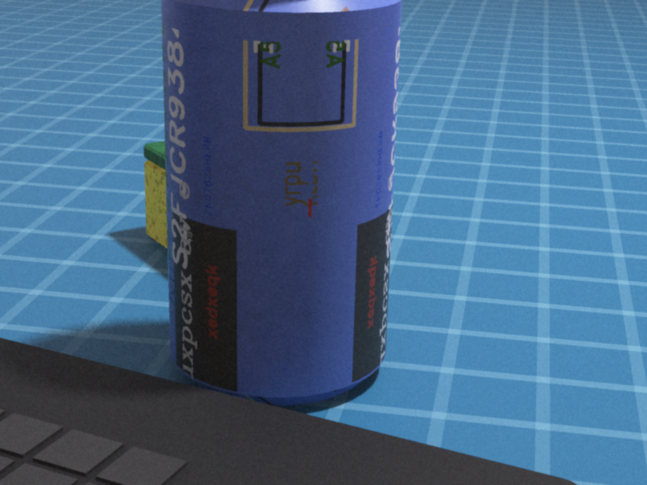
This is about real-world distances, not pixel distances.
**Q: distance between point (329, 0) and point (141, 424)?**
The 3D distance between point (329, 0) and point (141, 424) comes to 12.3cm.

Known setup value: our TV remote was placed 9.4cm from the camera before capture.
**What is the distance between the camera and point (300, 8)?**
The distance from the camera to point (300, 8) is 29.7cm.

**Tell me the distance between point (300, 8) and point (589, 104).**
The straight-line distance between point (300, 8) and point (589, 104) is 46.6cm.

